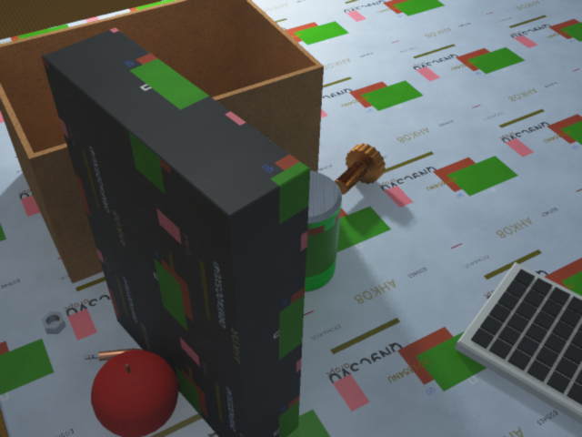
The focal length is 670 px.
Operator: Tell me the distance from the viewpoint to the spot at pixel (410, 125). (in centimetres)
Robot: 89.5cm
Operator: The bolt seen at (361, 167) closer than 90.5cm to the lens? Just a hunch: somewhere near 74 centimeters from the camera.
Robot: yes
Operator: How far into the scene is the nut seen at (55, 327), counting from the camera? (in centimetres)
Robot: 64.6cm
